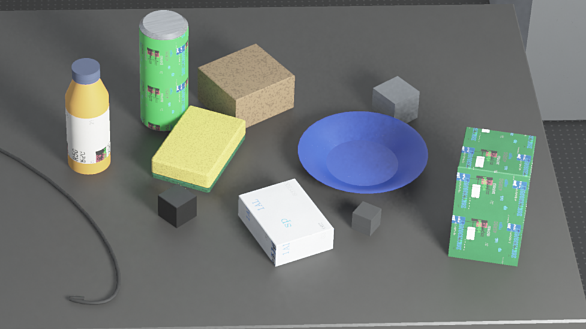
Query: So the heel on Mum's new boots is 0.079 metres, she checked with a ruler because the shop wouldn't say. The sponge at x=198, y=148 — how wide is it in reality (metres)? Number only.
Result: 0.07
